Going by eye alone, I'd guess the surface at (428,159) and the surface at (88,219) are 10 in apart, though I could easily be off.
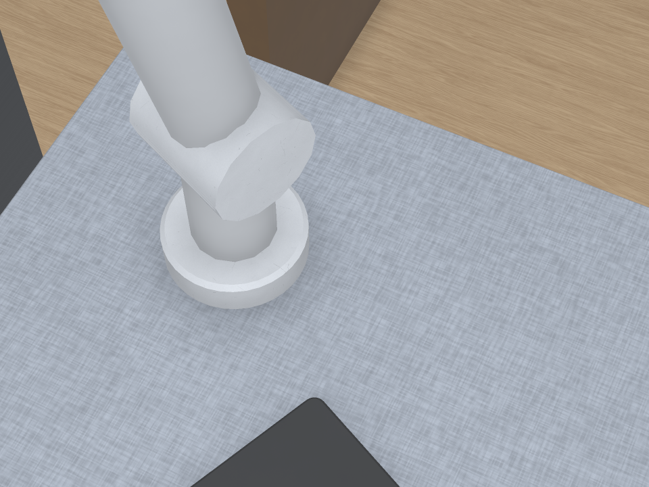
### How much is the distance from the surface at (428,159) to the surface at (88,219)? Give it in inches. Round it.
11 in

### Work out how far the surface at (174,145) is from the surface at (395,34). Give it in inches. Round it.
60 in

